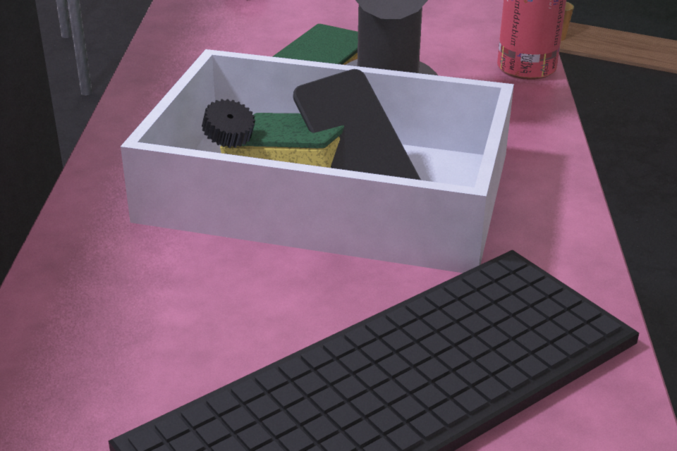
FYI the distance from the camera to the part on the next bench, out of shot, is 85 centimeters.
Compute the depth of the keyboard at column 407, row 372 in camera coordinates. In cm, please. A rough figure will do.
approximately 70 centimeters
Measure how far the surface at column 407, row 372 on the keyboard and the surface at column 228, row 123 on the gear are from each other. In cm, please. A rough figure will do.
approximately 30 centimeters
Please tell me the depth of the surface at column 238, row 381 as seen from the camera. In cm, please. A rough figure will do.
approximately 69 centimeters
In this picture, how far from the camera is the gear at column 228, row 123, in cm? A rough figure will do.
approximately 88 centimeters
